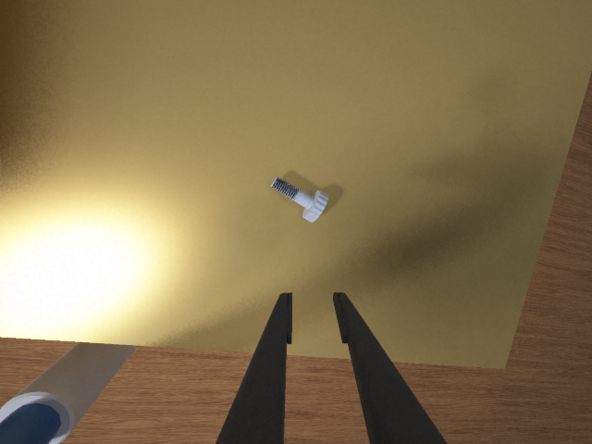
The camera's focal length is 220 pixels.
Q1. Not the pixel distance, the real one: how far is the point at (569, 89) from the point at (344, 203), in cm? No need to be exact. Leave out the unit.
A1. 50

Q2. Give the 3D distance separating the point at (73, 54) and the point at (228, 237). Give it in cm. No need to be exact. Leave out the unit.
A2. 30

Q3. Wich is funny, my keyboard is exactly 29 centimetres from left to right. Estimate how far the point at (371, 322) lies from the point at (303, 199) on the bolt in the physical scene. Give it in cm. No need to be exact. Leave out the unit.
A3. 26

